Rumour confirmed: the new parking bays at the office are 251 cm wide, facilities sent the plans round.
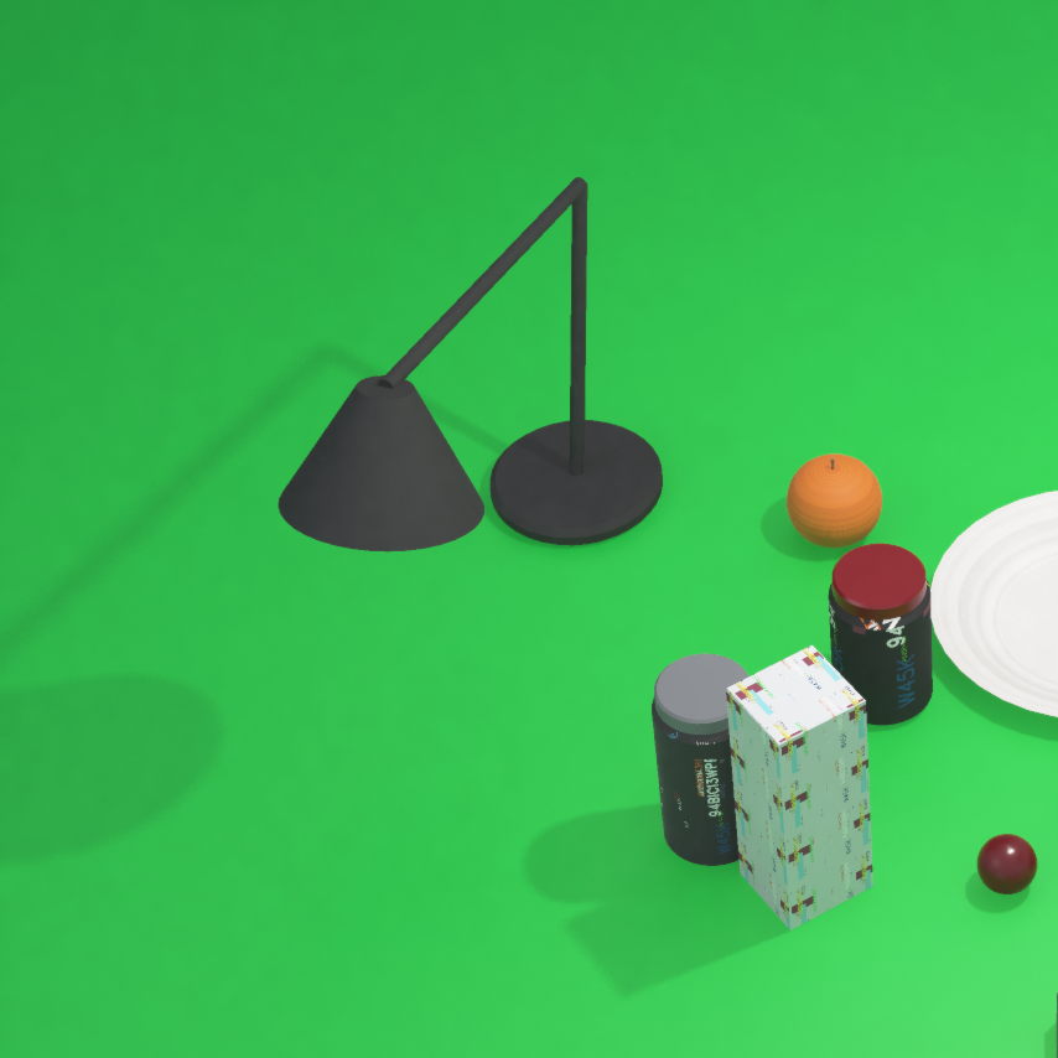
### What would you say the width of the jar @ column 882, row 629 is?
about 7 cm

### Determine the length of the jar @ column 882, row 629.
about 14 cm

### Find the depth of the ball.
about 250 cm

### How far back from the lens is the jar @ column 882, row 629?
about 257 cm

